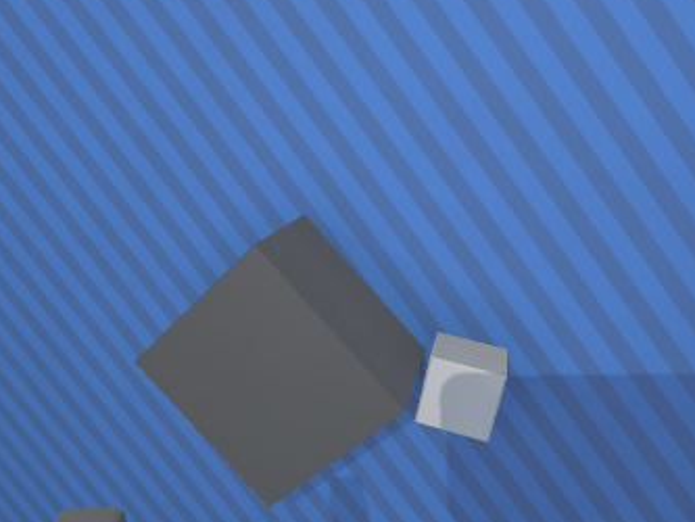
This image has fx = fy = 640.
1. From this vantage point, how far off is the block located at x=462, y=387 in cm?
Around 34.5 cm.
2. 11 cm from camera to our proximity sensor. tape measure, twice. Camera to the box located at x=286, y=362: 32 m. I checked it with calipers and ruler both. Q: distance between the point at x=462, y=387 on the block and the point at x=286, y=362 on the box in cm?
Around 9.7 cm.
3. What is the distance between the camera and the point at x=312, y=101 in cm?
Roughly 36.8 cm from the viewpoint.
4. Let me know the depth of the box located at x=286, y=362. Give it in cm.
That 32 m doesn't fit this picture. I'd estimate 31.8 cm.
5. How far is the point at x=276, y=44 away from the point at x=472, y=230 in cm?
I get 15.1 cm.
